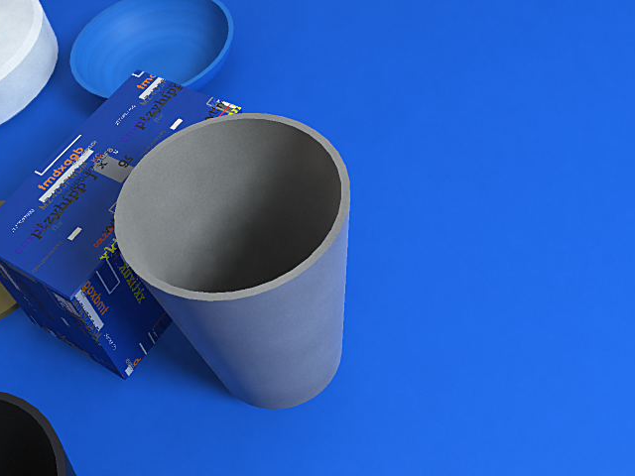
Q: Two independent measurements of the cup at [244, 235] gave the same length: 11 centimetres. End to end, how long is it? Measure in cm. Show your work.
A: True size ≈ 11.0 cm (given)
Answer: 11.0 cm
